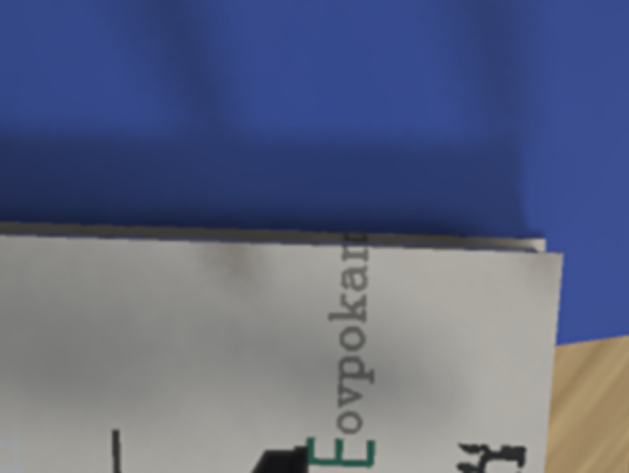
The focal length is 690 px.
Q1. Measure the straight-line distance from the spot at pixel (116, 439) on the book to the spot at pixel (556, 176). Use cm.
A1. 9.4

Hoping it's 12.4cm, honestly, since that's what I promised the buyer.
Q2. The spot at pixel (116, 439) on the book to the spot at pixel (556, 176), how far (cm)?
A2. 9.4

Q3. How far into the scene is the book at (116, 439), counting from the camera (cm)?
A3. 12.7

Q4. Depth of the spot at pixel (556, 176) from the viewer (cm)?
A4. 12.4

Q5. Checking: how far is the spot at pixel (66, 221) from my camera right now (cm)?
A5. 13.1

